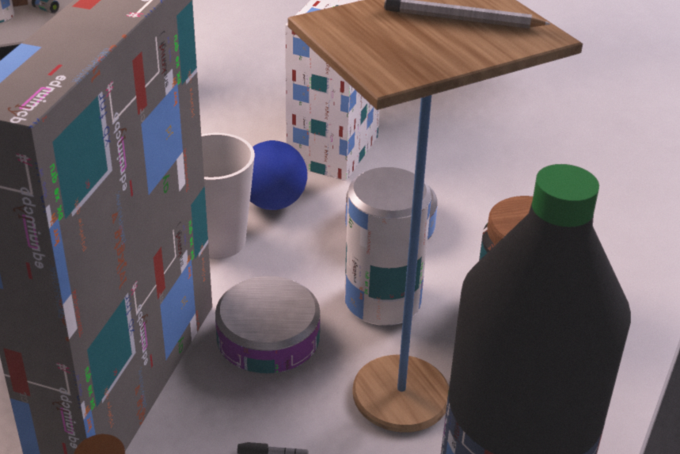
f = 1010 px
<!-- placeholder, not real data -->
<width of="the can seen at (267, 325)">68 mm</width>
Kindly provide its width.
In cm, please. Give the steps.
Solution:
Depth ≈ 79.9 cm
Edge pixels: (215, 324), (319, 324)
Size in pixels = 319 - 215 = 104 px
True size = depth * size in pixels / focal length = 79.9 * 104 / 1010 = 8.2 cm
